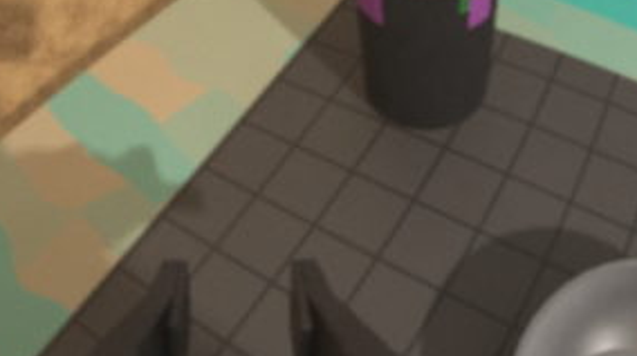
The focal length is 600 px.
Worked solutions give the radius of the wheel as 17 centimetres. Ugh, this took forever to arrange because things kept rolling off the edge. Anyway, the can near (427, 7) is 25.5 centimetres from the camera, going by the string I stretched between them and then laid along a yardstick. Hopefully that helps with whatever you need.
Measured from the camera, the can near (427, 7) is 25.5 centimetres away.
